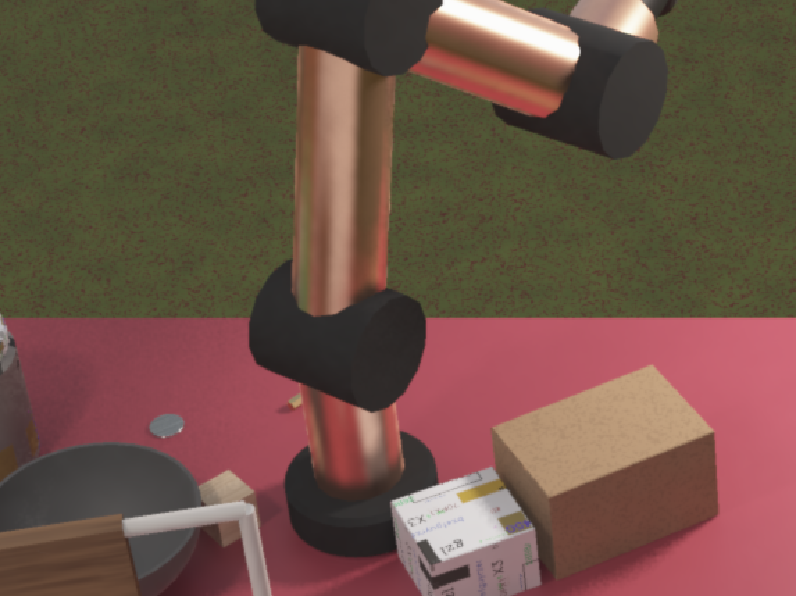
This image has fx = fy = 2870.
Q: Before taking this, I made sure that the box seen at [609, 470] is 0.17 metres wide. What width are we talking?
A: 0.17 metres
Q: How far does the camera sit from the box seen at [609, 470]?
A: 2.35 metres
